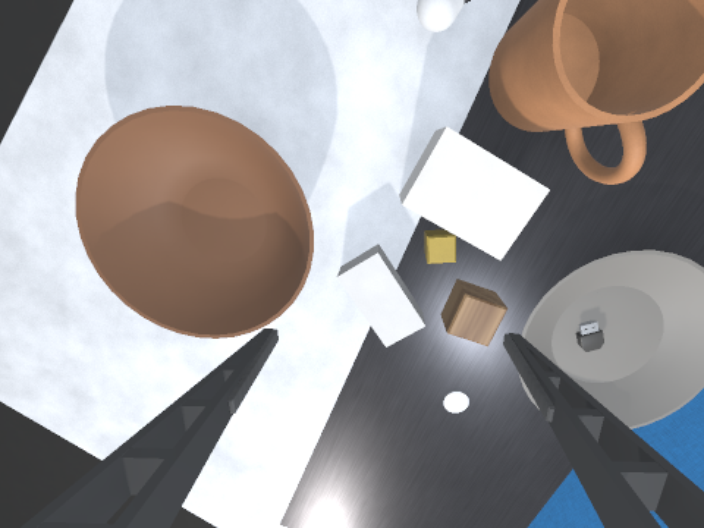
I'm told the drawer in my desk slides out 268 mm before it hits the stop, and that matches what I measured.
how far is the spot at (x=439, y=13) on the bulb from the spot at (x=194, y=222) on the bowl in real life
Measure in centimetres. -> 22.8
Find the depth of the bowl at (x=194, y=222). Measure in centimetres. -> 29
